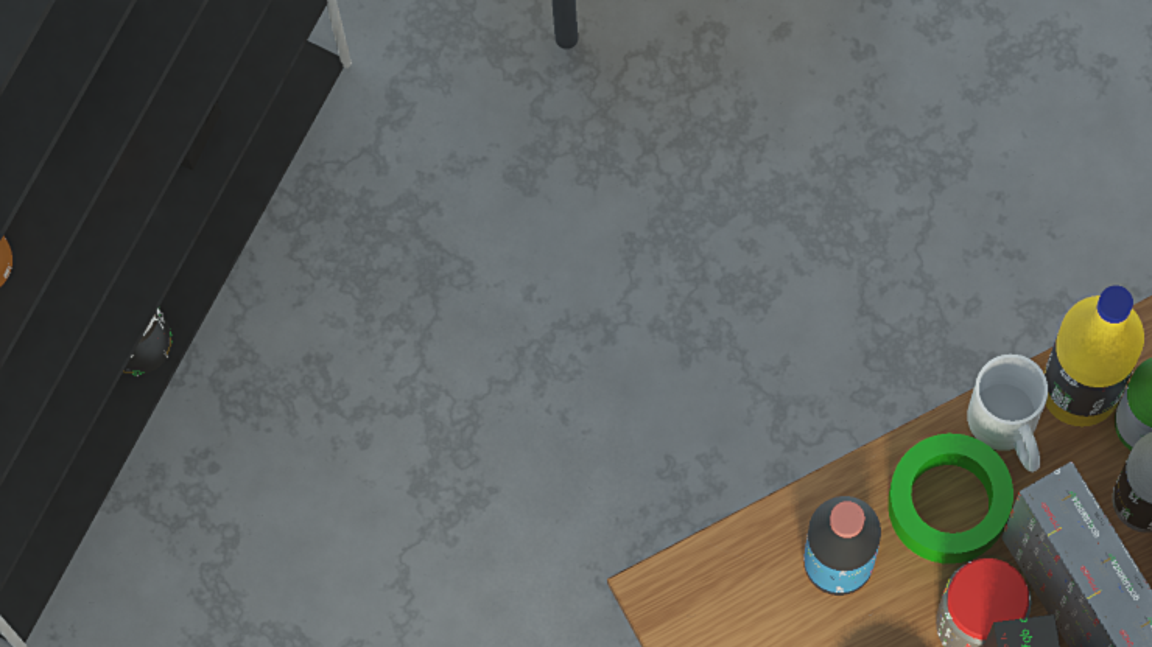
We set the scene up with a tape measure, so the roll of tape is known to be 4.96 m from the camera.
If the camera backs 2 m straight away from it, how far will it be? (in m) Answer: 6.96
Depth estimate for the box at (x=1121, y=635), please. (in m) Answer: 4.7
